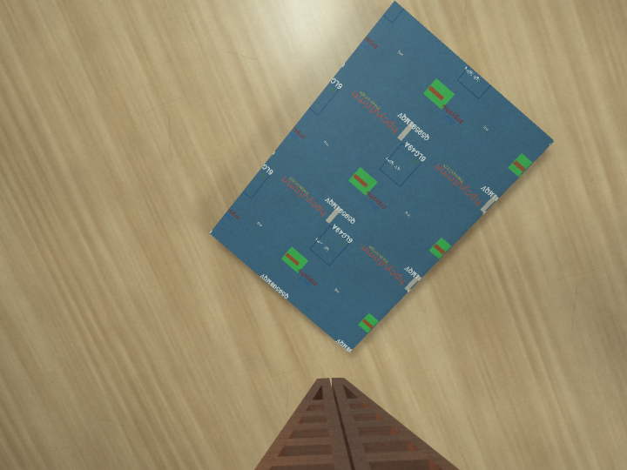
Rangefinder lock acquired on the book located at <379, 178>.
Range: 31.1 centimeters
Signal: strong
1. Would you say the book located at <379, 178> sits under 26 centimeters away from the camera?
No
